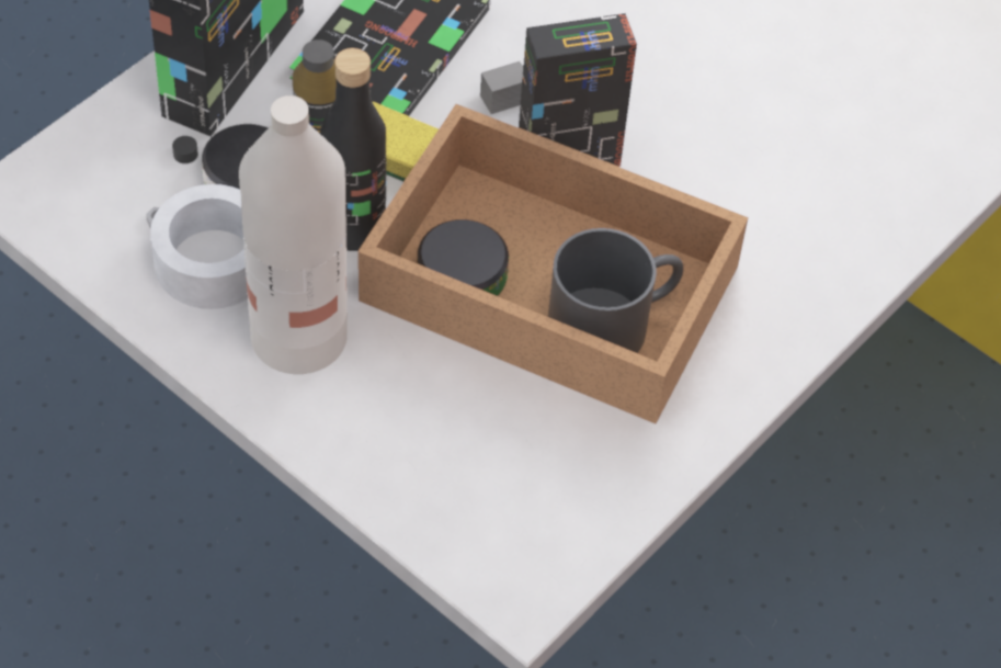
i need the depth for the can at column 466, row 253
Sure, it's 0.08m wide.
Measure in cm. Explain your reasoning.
Physical size ≈ 8.0 cm, as given
Opposite edges: (425, 233), (508, 267)
Apparent size = √((508 − 425)² + (267 − 233)²) = 90 px
Focal length ≈ 2280 px
Depth = focal length × physical size ÷ apparent size = 2280 × 8.0 ÷ 90 = 202.7 cm
